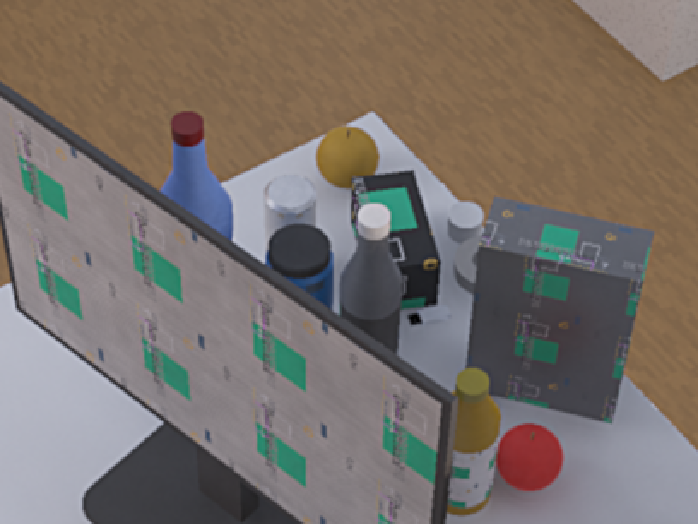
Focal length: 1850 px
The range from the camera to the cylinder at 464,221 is 1.98 metres.
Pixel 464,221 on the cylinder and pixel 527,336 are 0.24 metres apart.
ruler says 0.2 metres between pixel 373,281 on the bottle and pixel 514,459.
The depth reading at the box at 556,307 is 1.62 metres.
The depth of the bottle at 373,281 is 1.63 metres.
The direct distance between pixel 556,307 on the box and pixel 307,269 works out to 0.23 metres.
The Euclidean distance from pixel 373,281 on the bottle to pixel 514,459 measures 0.2 metres.
